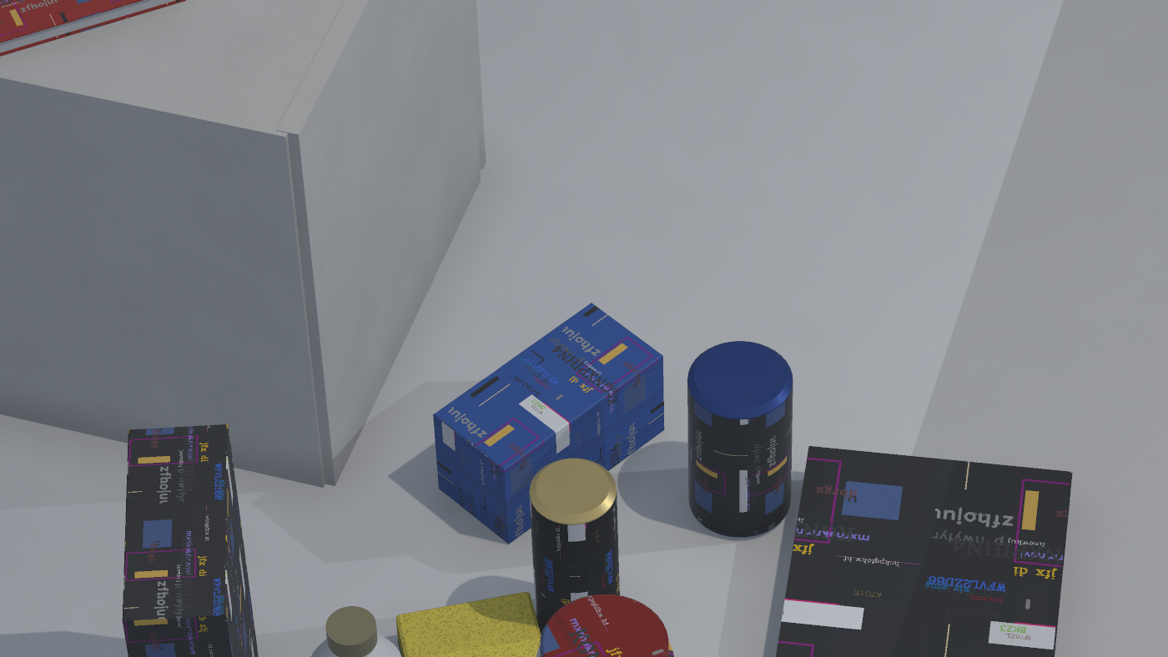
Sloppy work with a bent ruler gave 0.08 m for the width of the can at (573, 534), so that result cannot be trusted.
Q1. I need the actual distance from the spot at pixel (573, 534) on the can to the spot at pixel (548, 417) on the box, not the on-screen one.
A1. Somewhere around 0.15 m.

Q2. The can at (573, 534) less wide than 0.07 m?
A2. yes

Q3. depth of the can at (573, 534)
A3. Approximately 2.5 m.

